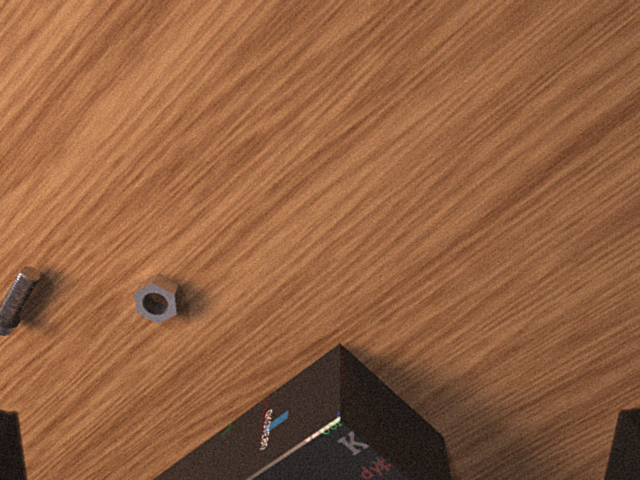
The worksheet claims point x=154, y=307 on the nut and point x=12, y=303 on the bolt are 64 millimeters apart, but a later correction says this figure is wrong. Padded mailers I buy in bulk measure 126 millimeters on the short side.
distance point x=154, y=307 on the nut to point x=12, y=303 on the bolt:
56 millimeters
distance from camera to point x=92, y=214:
232 millimeters
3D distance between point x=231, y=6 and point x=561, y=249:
144 millimeters
